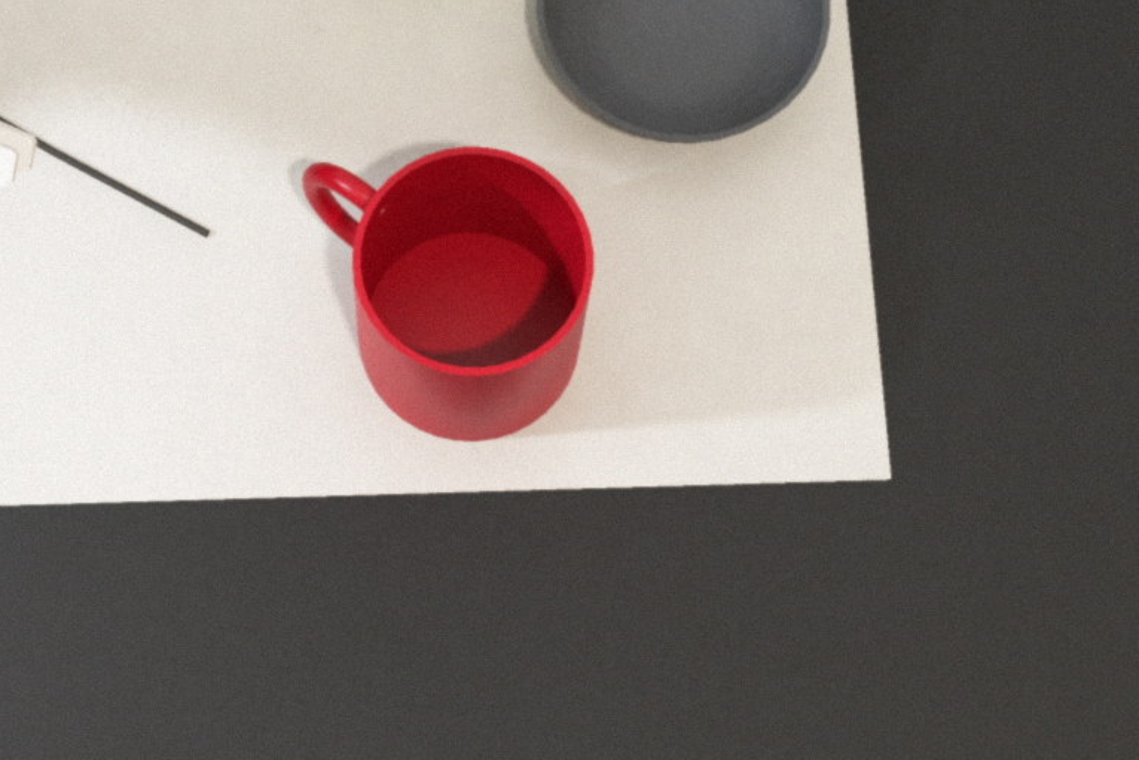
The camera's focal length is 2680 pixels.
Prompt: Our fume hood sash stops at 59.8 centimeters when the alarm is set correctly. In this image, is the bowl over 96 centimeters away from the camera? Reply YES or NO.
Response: YES.

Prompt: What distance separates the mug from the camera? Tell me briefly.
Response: That's 109 centimeters.

